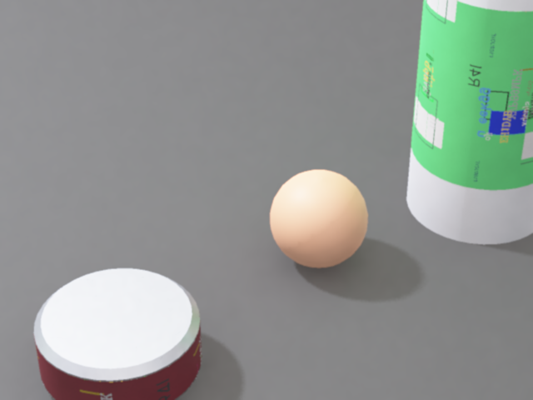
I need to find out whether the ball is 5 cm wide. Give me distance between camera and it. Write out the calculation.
Actual size ≈ 5.6 cm
Opposite edges: (270, 218), (367, 218)
Apparent size = 367 - 270 = 97 px
Focal length ≈ 1160 px
Depth = focal length * actual size / apparent size = 1160 * 5.6 / 97 = 67.0 cm
